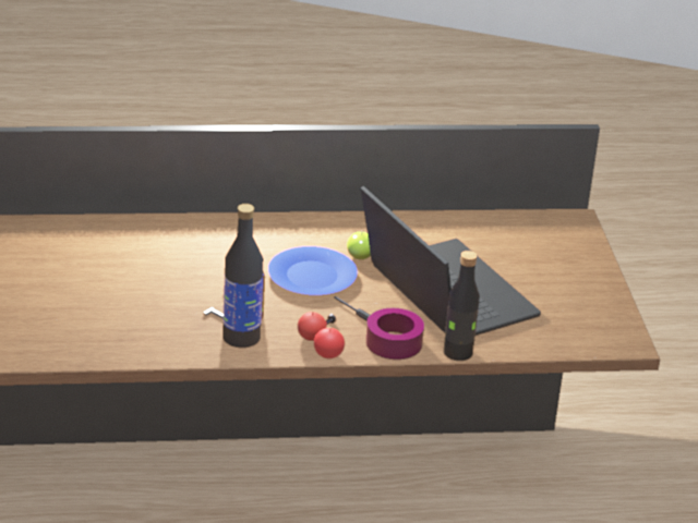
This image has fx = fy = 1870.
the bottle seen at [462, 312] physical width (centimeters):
6
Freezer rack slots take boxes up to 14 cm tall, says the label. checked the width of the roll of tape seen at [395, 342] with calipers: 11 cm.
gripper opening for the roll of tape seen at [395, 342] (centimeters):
11
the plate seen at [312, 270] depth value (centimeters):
394
